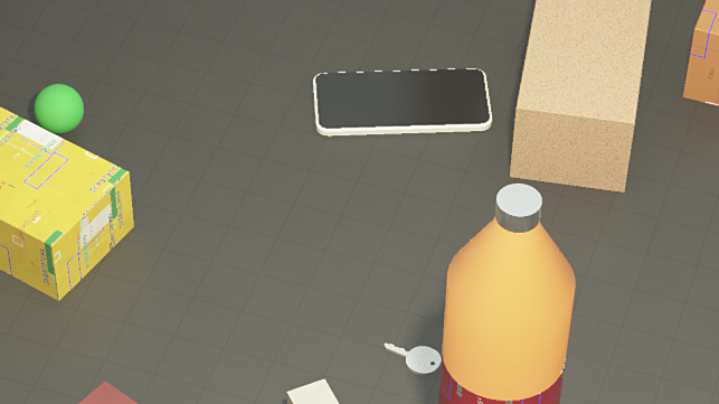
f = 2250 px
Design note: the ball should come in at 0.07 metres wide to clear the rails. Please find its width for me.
Probably around 0.04 metres.
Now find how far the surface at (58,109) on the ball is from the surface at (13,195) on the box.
Just about 0.14 metres.
